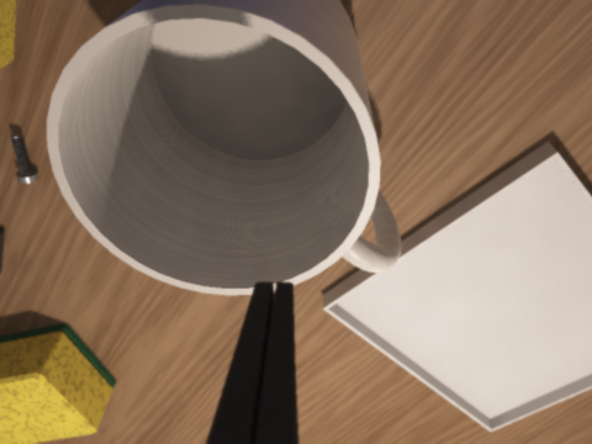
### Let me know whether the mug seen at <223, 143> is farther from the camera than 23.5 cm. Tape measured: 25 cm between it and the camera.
yes

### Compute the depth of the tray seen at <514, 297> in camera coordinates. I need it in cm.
~30.8 cm

